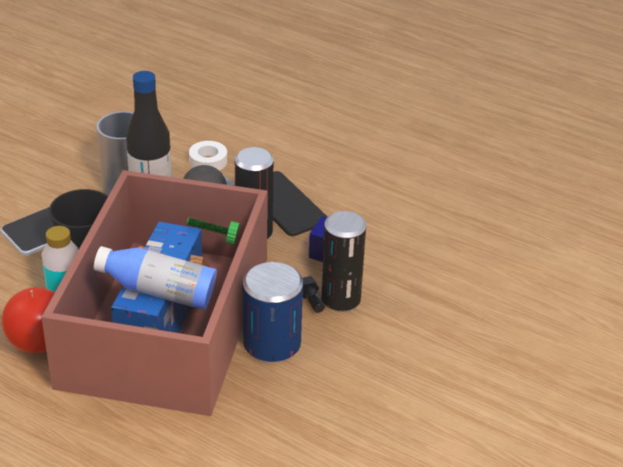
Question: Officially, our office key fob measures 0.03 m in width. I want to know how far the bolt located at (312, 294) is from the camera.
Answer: Approx. 1.59 m.

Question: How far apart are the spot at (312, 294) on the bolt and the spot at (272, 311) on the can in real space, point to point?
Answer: Approx. 0.14 m.

